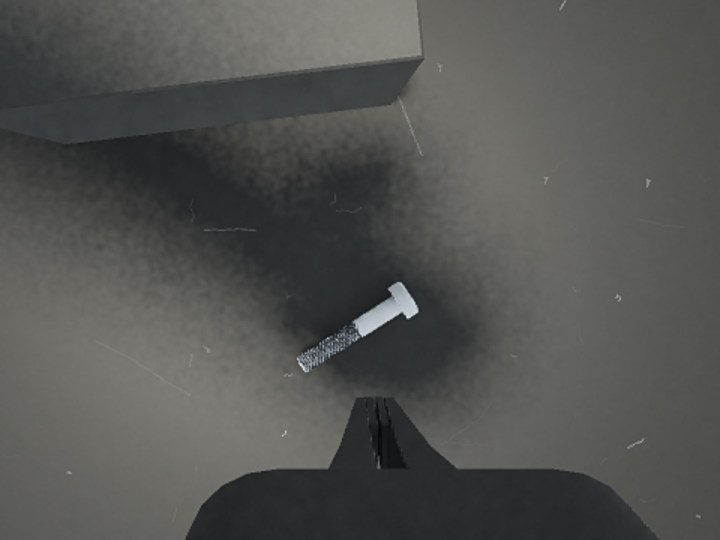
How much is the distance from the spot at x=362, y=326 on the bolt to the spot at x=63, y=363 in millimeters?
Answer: 130 millimeters
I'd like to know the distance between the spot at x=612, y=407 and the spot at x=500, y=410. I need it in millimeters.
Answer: 51 millimeters
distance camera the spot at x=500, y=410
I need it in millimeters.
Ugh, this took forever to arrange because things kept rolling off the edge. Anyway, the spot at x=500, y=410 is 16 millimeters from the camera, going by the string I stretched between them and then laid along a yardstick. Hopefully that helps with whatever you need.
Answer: About 246 millimeters, going by the photo. Is 16 millimeters a typo?
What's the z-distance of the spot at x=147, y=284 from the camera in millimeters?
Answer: 227 millimeters
